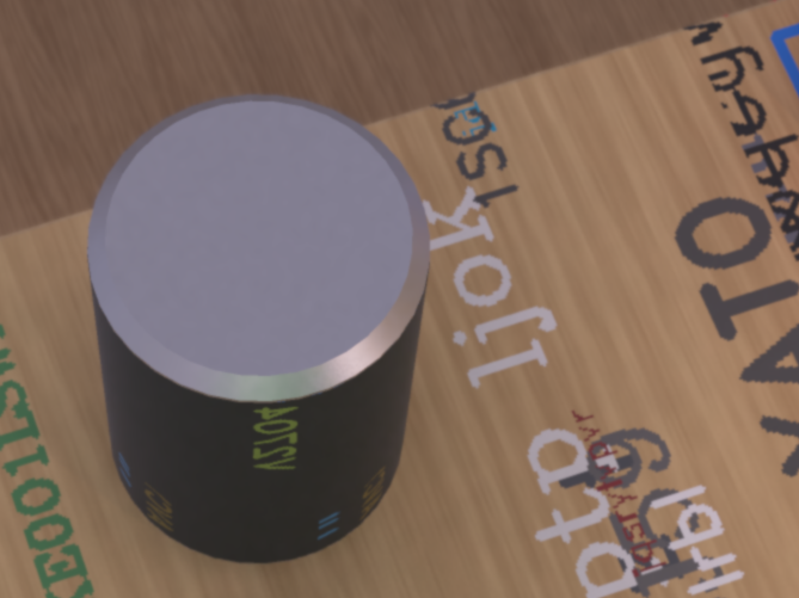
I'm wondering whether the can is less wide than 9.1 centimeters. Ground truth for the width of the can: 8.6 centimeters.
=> Yes
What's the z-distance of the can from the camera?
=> Around 68.2 centimeters
